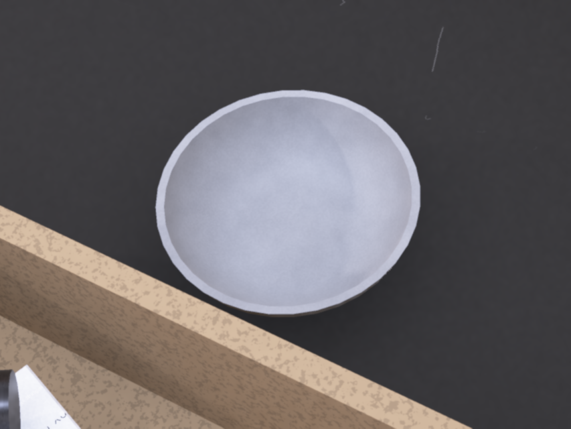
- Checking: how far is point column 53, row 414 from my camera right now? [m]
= 0.453
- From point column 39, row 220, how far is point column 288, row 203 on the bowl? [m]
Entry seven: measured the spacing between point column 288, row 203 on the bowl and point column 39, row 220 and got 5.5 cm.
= 0.055
